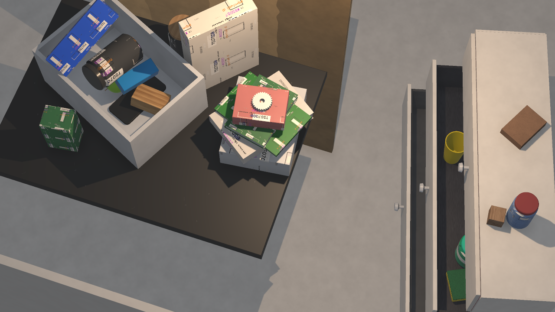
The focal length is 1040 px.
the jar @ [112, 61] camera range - 270 cm
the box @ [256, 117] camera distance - 264 cm
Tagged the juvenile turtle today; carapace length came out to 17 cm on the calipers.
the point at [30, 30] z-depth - 398 cm
